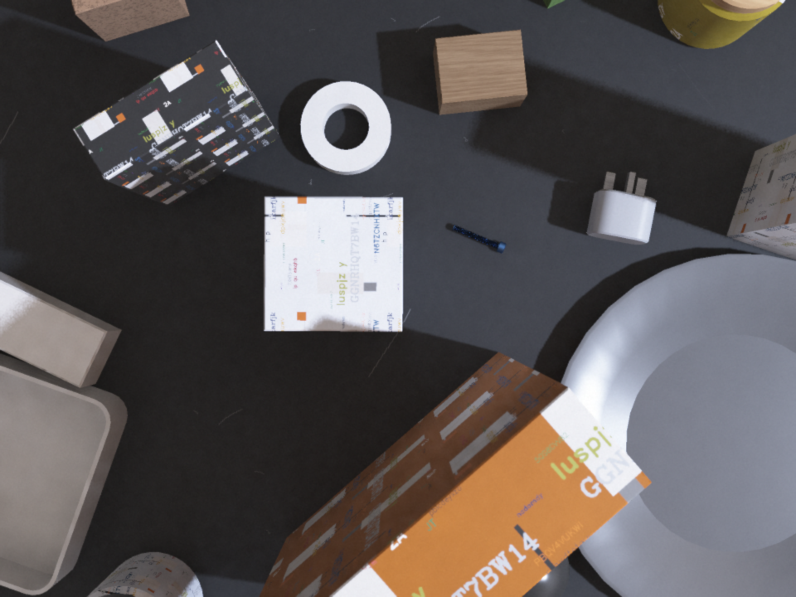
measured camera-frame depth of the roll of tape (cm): 74
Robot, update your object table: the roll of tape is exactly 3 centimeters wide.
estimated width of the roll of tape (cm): 3
